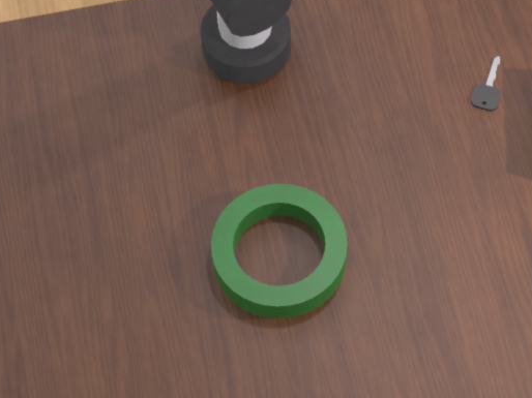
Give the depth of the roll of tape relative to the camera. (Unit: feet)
4.3 ft

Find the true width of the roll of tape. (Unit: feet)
0.4 ft

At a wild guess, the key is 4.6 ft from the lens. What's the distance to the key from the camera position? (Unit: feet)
4.5 ft

